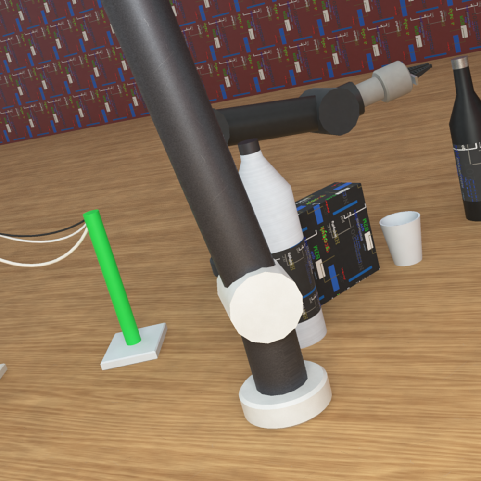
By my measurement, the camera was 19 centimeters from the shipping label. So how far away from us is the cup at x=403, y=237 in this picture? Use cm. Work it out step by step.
Actual size ≈ 5.8 cm
Endpoints: (387, 242), (421, 235)
Size in the image = sqrt((421 - 387)^2 + (242 - 235)^2) = 35 px
Focal length ≈ 770 px
Distance = focal length * actual size / size in the image = 770 * 5.8 / 35 = 127.6 cm
